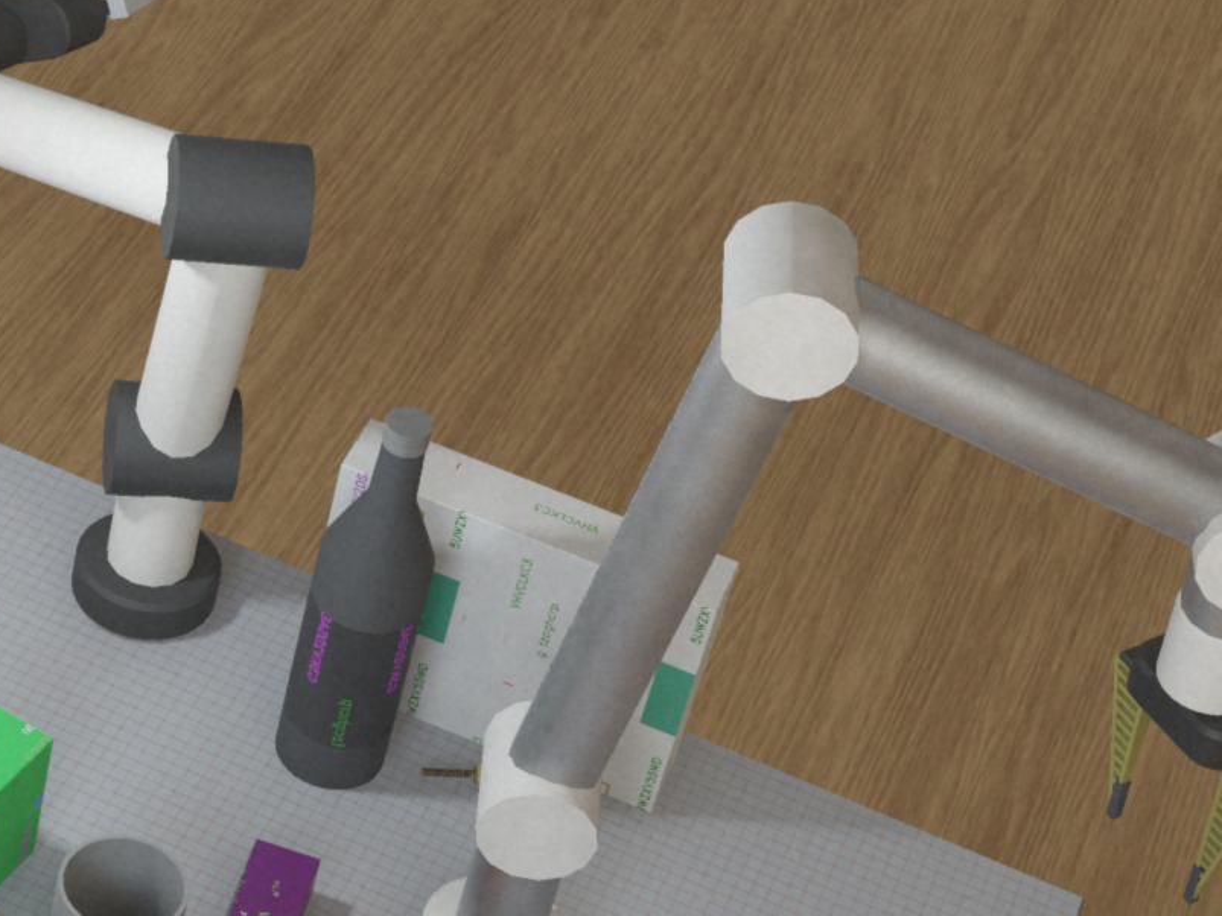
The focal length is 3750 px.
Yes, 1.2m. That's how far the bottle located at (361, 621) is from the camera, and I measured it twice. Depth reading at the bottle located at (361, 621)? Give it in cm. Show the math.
Distance = 120.0 cm (your figure)
So the depth is 120.0 cm.
